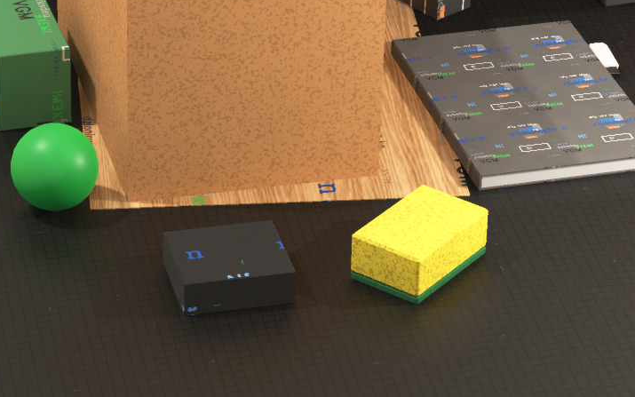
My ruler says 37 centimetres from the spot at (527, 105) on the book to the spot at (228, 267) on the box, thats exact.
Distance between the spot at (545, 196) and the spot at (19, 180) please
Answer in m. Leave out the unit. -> 0.41
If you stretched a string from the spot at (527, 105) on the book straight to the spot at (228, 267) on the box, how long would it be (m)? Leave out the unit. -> 0.37
